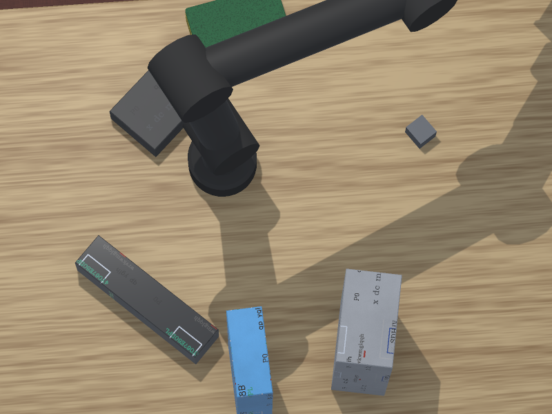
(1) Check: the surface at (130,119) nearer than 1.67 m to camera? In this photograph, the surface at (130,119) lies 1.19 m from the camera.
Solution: Yes.
